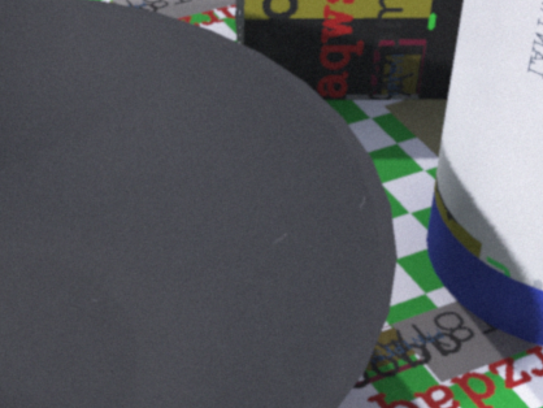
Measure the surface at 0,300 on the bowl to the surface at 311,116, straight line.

It's about 7.7 cm.

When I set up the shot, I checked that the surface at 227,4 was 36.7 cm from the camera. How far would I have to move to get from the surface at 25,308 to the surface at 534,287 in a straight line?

Straight line: 10.6 cm.

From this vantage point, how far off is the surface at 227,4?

No need to estimate: it's 36.7 cm.

